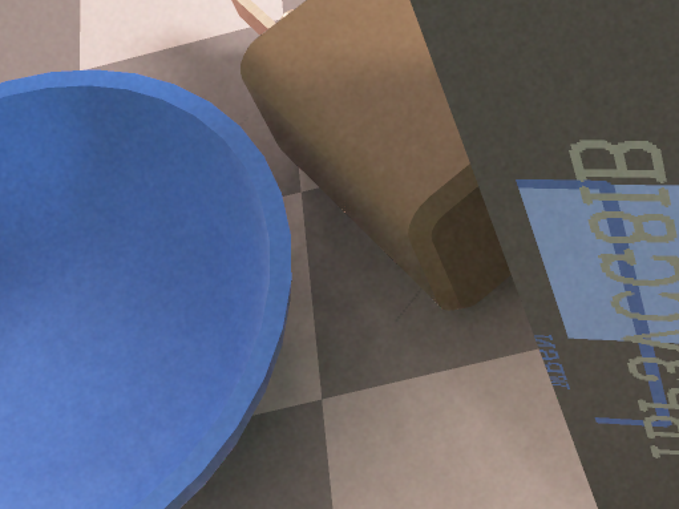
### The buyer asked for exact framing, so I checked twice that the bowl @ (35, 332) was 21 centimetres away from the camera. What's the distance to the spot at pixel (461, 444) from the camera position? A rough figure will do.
about 19 centimetres

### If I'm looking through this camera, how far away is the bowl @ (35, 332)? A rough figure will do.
21 centimetres

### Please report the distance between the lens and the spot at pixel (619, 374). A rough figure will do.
about 13 centimetres

